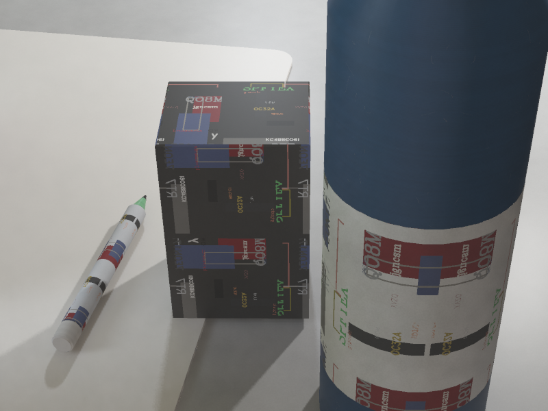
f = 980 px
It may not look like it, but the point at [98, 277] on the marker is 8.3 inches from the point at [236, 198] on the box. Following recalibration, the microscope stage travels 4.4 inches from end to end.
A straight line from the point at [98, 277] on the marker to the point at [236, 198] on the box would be 8.3 inches long.
